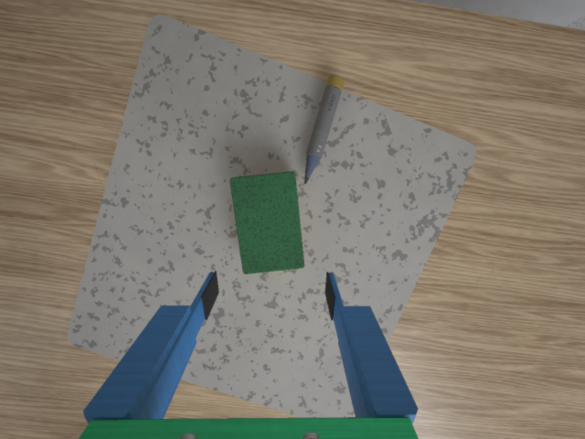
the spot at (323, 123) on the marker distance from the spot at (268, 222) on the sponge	4.3 inches
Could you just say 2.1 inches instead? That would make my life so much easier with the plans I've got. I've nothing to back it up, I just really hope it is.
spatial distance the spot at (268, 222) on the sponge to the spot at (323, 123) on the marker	4.3 inches
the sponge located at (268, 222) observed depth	8.4 inches
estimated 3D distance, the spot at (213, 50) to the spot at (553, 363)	20.8 inches
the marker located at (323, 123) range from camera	8.4 inches
